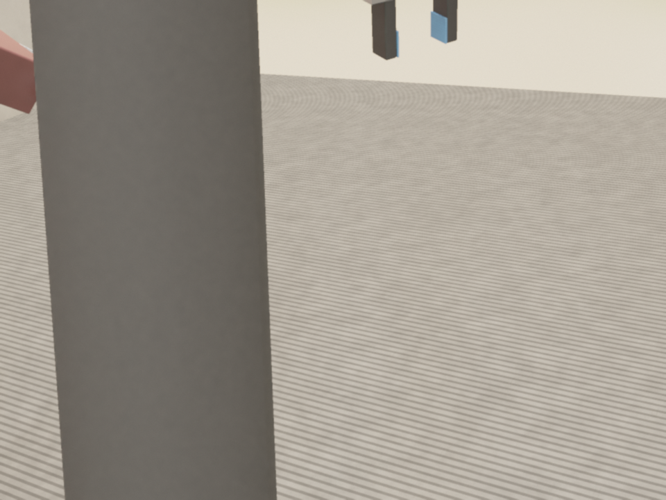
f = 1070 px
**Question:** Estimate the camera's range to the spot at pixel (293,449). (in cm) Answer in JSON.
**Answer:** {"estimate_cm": 221.7}

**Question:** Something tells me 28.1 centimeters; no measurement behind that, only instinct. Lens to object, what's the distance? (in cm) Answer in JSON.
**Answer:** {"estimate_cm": 221.7}

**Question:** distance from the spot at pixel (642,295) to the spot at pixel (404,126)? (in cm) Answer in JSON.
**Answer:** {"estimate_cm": 192.3}

